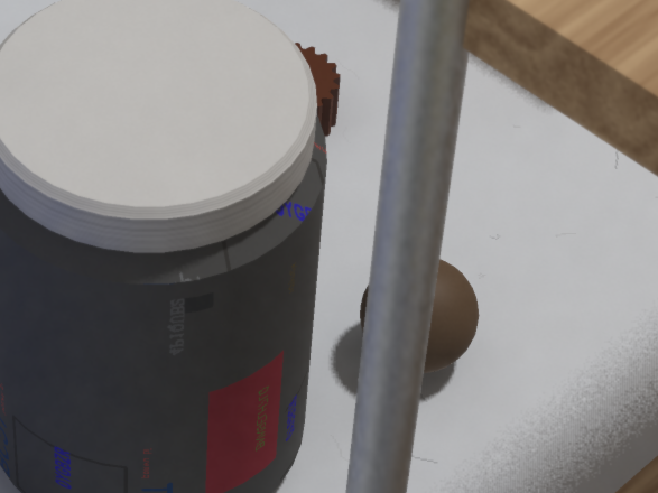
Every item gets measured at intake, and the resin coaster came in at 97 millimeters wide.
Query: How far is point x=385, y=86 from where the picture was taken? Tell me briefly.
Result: About 752 millimeters.
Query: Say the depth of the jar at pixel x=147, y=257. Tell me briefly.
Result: Roughly 550 millimeters from the viewpoint.
